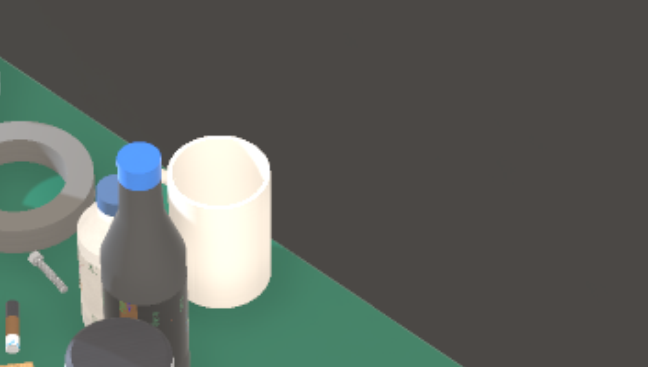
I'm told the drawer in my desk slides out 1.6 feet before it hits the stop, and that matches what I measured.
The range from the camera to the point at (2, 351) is 8.4 feet.
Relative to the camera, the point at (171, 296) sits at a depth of 8 feet.
